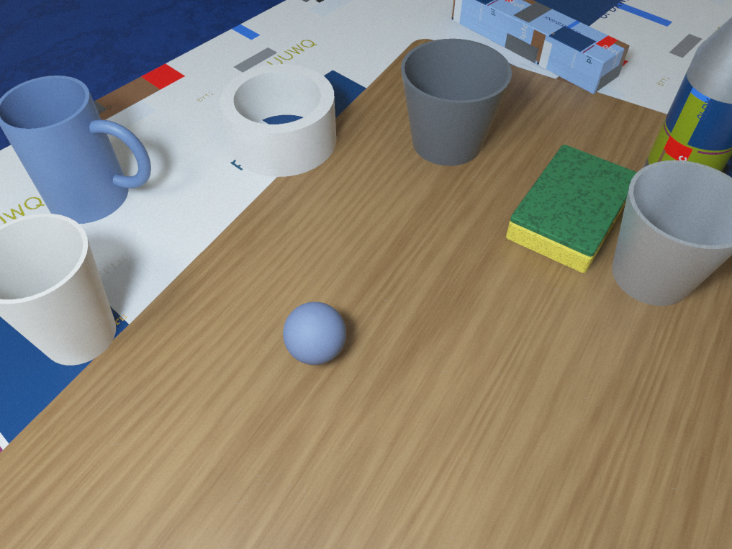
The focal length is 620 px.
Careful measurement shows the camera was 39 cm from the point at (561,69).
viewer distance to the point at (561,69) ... 39 cm
